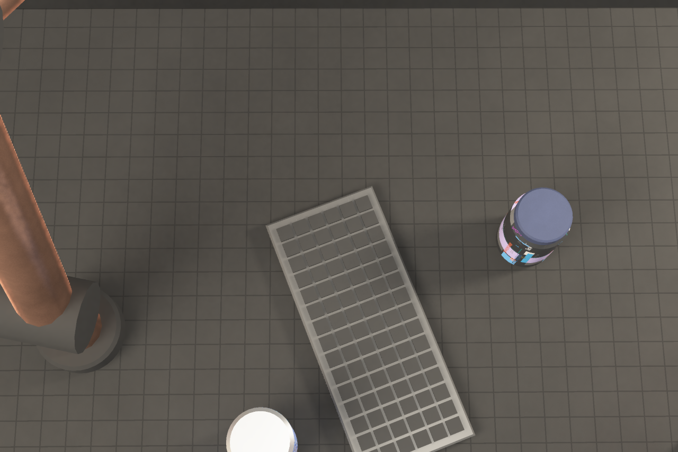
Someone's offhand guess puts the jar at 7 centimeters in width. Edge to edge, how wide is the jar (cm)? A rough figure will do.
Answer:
Roughly 6 centimeters
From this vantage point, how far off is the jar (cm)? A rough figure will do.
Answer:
Roughly 102 centimeters
